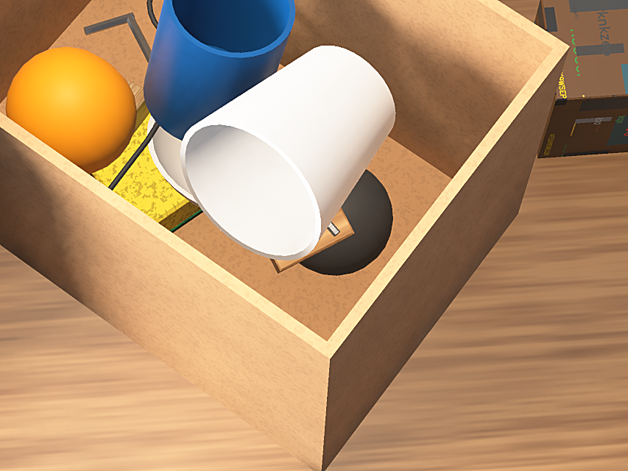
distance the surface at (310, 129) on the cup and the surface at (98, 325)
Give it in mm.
254 mm.
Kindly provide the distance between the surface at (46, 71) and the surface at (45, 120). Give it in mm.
27 mm.
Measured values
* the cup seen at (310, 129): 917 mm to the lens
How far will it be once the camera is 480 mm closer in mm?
437 mm.
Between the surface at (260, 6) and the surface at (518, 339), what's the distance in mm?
257 mm.
